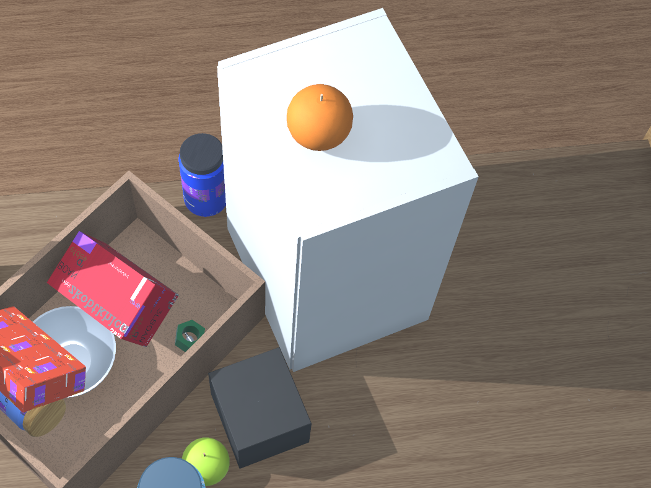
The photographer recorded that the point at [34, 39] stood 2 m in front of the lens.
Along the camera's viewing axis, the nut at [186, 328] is 1.1 m out.
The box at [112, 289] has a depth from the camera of 1 m.
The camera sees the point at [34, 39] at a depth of 2 m.
